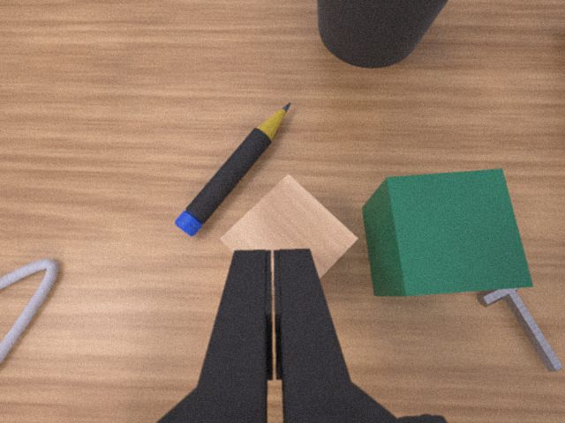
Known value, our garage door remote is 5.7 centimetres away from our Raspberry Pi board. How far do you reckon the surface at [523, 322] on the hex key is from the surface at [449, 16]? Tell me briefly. About 17.1 centimetres.
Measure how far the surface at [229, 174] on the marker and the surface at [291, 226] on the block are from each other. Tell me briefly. approx 5 centimetres
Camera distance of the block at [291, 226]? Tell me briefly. Looks like 12.3 centimetres.
